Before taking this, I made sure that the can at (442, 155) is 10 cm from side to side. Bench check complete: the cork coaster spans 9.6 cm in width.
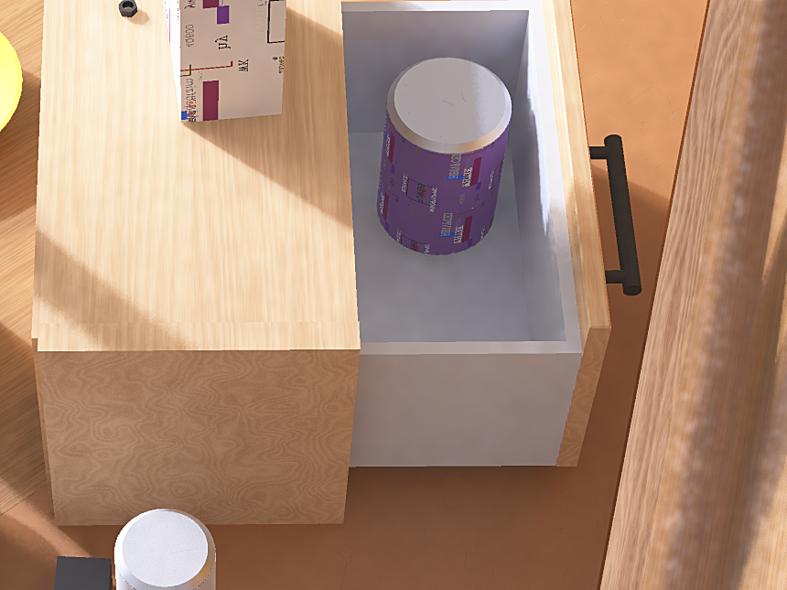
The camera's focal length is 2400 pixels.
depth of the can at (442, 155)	194 cm
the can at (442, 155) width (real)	10 cm
